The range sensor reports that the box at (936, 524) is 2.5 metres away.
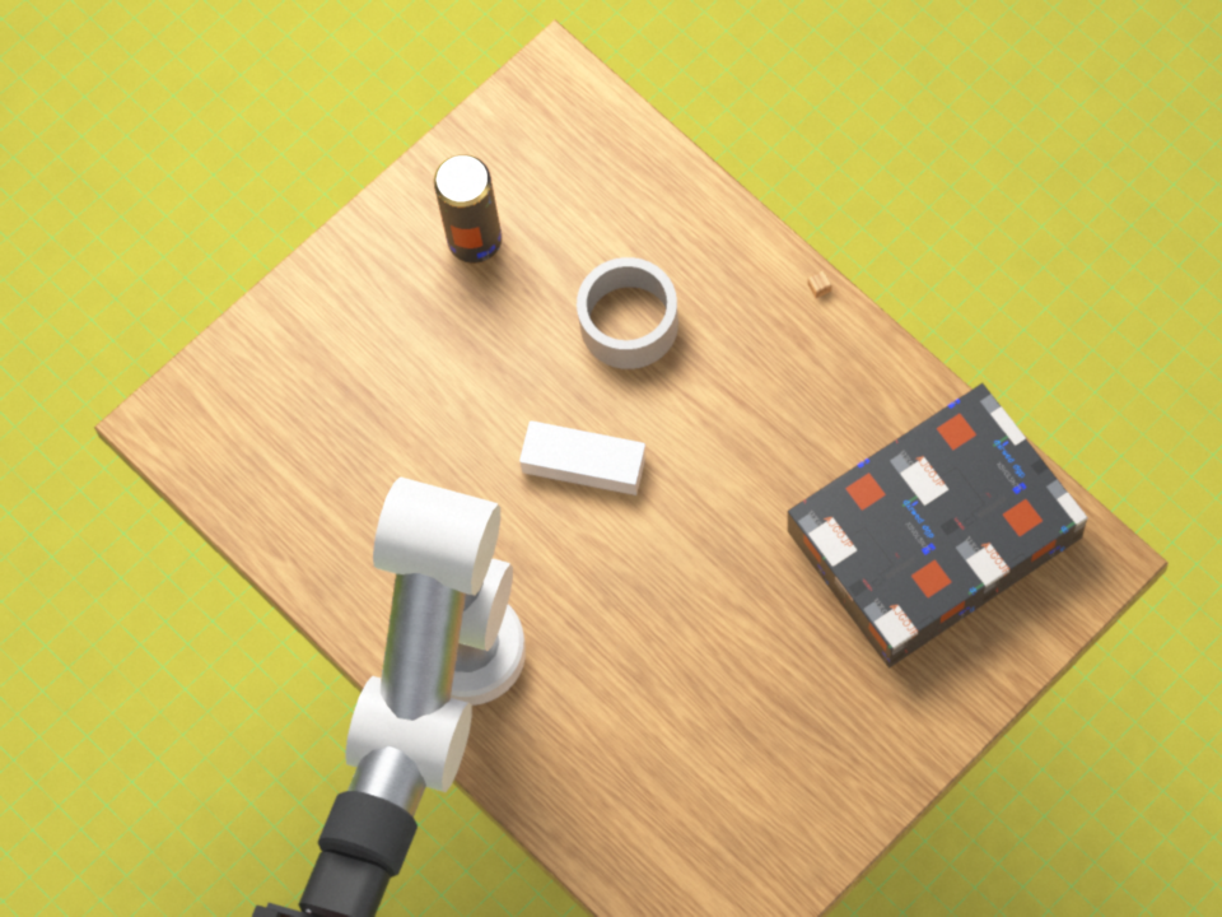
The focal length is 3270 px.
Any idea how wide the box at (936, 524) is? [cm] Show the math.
Distance from the camera = 250.0 cm, as given
Edge pixels: (833, 593), (1037, 454)
Span in pixels = √((1037 − 833)² + (593 − 454)²) = 247 px
True span = distance from the camera × span in pixels ÷ focal length = 250.0 × 247 ÷ 3270 = 18.9 cm
